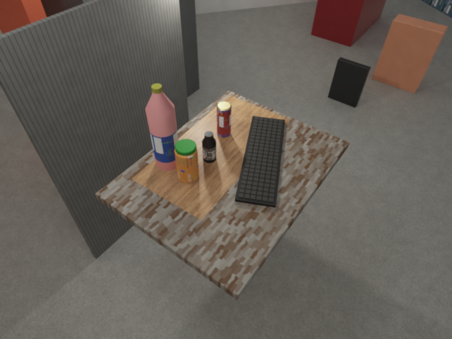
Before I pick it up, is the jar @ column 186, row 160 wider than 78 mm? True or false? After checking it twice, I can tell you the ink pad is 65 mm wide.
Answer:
false
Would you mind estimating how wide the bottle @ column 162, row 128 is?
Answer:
My estimate is 85 mm.
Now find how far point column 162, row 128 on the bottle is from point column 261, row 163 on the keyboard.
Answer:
My estimate is 365 mm.
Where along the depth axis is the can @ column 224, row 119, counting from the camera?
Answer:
I'd estimate 1232 mm.
